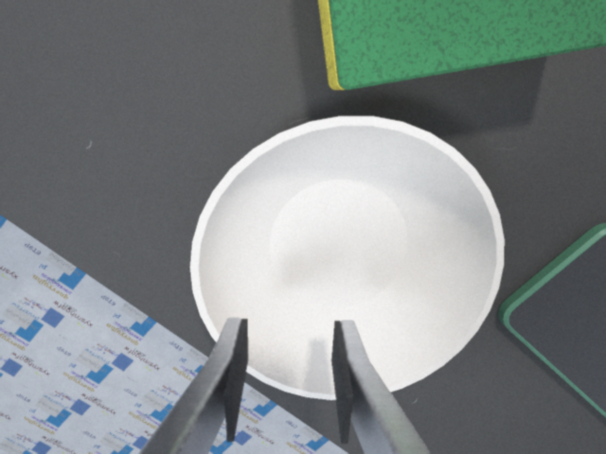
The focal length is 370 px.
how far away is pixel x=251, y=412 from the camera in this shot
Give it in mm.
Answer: approx. 1375 mm
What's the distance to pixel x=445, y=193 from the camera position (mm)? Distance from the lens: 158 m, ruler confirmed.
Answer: About 158 mm, going by the photo. Is 158 m a typo?
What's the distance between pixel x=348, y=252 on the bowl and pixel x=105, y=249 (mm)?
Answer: approx. 119 mm
